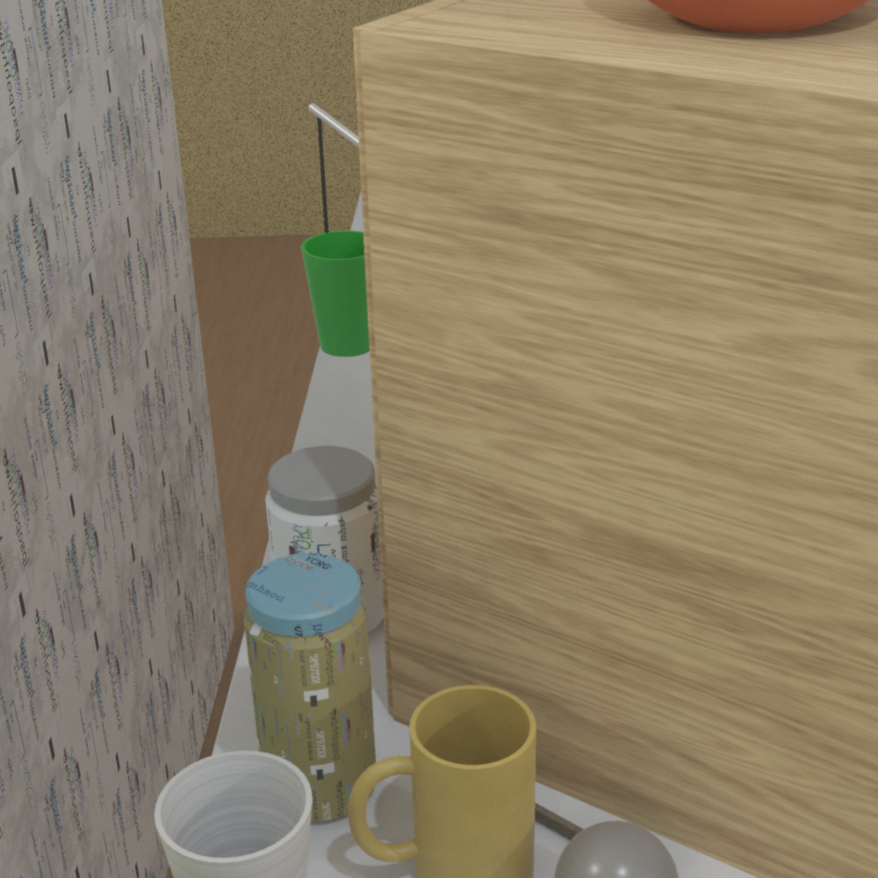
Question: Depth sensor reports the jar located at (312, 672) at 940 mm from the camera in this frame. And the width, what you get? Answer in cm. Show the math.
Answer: Depth = 94.0 cm (as stated)
Endpoints: (252, 690), (371, 683)
Size in the image = sqrt((371 - 252)^2 + (690 - 683)^2) = 119 px
Focal length: about 1390 px
Actual size = depth * size in the image / focal length = 94.0 * 119 / 1390 = 8.0 cm
